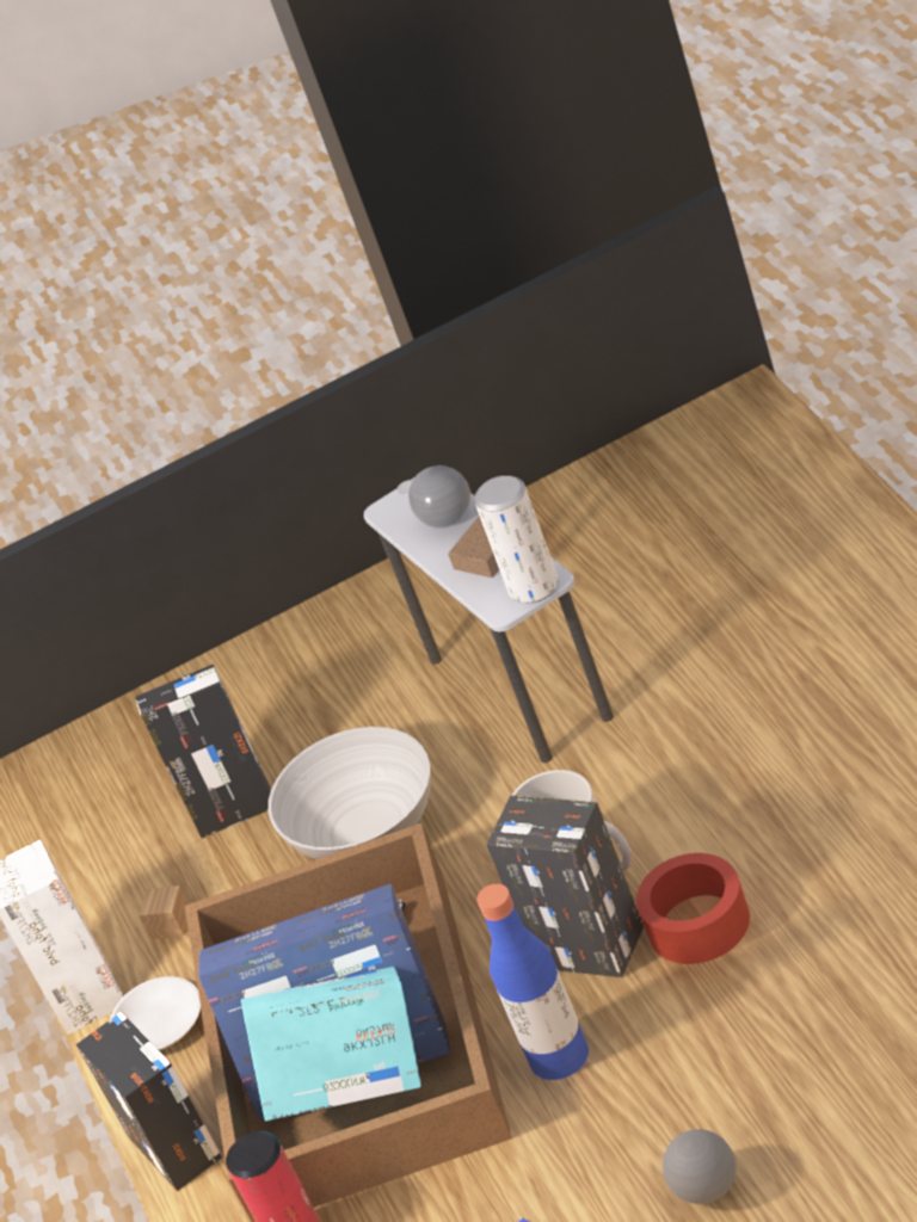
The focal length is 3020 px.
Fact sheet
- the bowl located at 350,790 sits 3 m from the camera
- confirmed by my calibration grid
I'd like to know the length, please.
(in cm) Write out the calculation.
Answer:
Depth = 300.0 cm (from the question)
Edge pixels: (270, 816), (428, 761)
Apparent size = √((428 - 270)² + (816 - 761)²) = 167 px
Actual size = depth · apparent size / focal length = 300.0 · 167 / 3020 = 16.6 cm
